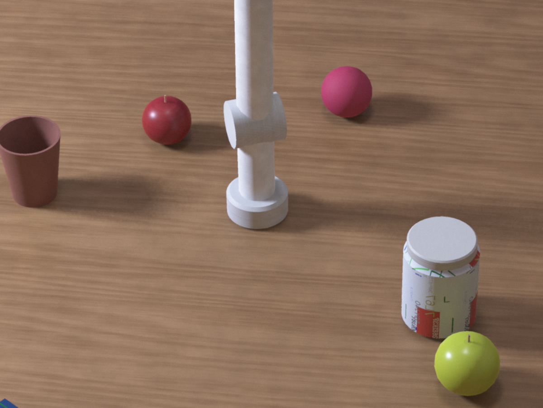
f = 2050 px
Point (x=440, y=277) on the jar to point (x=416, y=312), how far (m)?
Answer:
~0.07 m
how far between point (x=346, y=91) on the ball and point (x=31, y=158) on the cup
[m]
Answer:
~0.42 m
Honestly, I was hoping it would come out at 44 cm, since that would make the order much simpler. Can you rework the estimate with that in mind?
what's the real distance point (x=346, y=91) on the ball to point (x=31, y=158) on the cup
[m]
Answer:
~0.42 m
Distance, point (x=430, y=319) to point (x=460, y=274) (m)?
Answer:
~0.07 m
